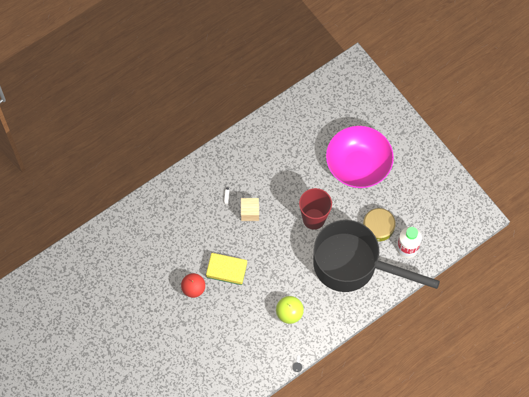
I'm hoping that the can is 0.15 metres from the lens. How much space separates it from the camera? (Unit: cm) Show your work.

Physical size: about 8.7 cm
Edge pixels: (370, 210), (391, 235)
Apparent size = sqrt((391 - 370)^2 + (235 - 210)^2) = 33 px
Focal length: about 1390 px
Depth = focal length * physical size / apparent size = 1390 * 8.7 / 33 = 366.5 cm
